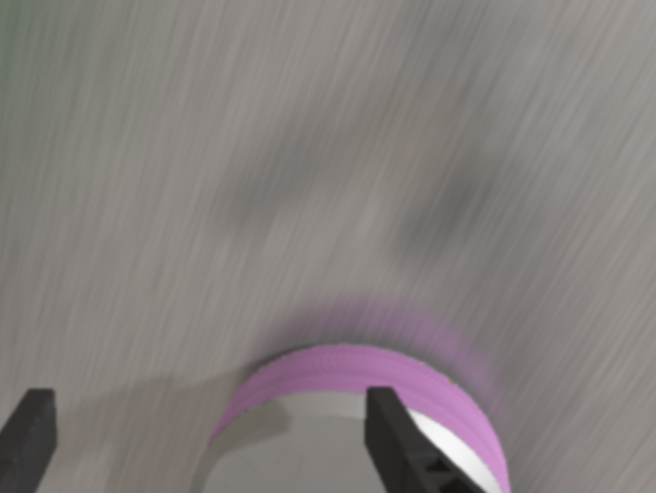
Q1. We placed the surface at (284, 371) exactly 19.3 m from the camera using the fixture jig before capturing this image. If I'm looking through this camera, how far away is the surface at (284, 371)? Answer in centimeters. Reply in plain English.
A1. I think there's been a mix-up: it looks like 19.3 cm, not 19.3 m.

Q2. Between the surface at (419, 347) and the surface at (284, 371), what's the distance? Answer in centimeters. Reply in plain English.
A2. It's about 3.8 cm.

